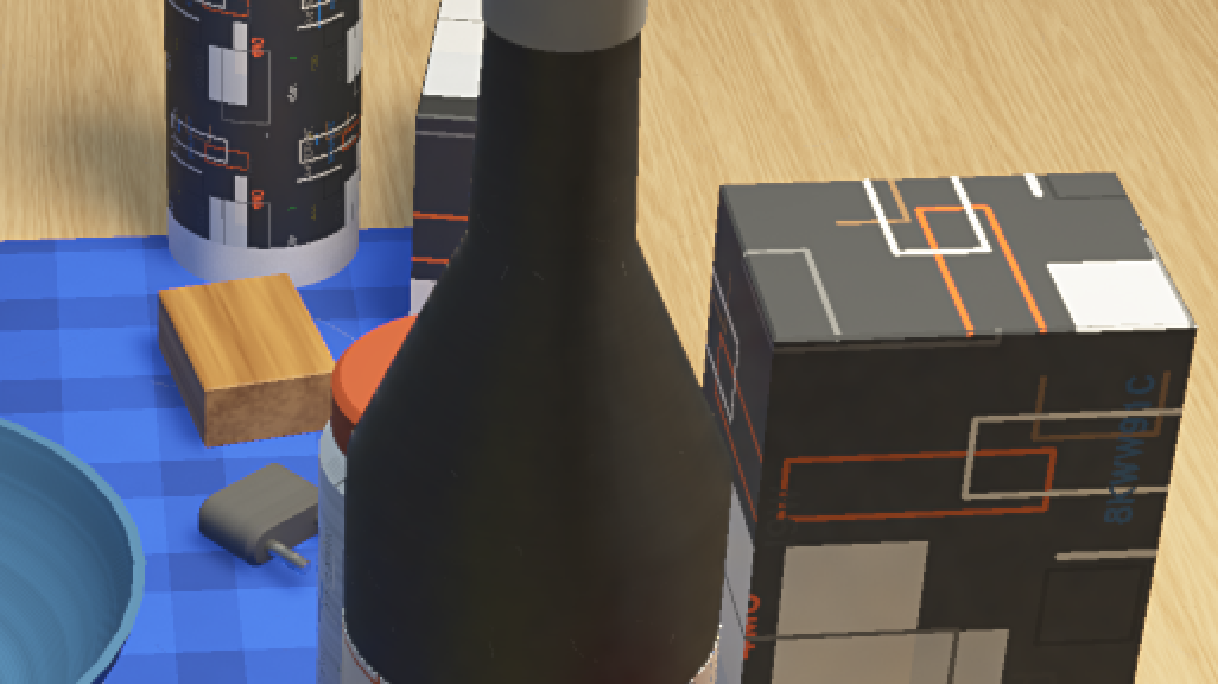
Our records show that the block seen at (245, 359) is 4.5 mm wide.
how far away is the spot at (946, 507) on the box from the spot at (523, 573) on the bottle Approx. 15.2 centimetres.
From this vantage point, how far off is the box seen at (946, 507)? Approx. 78.3 centimetres.
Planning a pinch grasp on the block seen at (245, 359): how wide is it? That 4.5 mm doesn't fit this picture. I'd estimate 4.5 centimetres.
